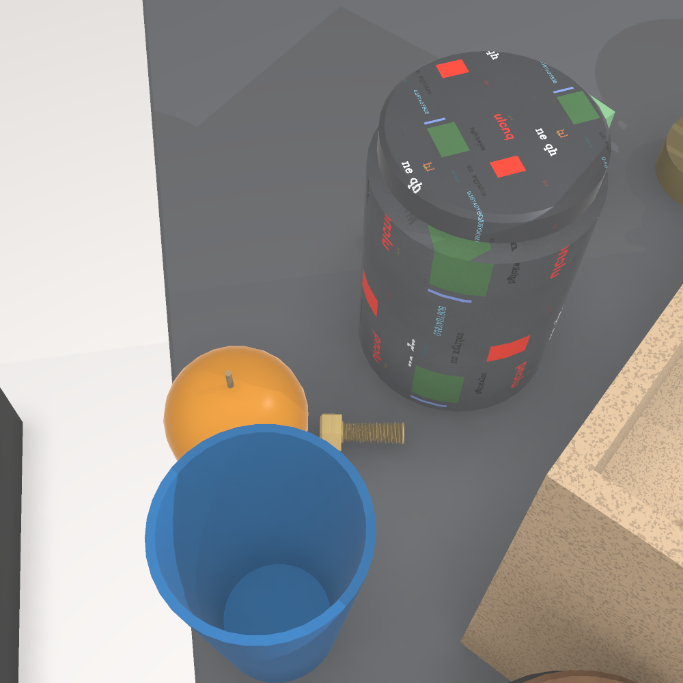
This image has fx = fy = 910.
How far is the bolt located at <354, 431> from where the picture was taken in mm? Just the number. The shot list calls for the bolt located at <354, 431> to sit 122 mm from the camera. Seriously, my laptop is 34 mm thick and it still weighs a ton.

402

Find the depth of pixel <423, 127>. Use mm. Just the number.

322

